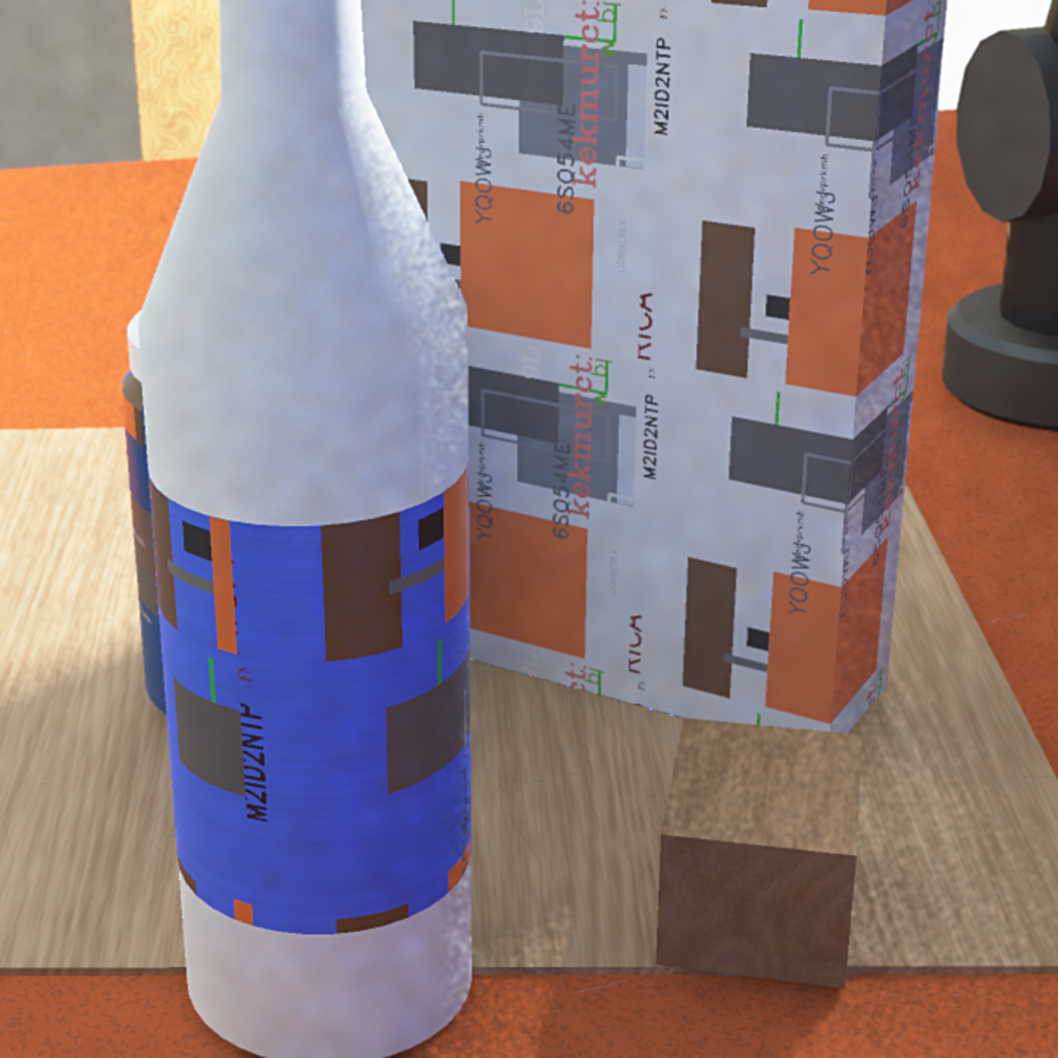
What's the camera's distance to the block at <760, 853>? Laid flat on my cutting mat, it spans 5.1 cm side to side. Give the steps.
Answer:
Real size = 5.1 cm (as stated)
Edge pixels: (662, 843), (856, 861)
Size in the image = √((856 - 662)² + (861 - 843)²) = 195 px
Focal length ≈ 2140 px
Distance = focal length · real size / size in the image = 2140 · 5.1 / 195 = 56.0 cm
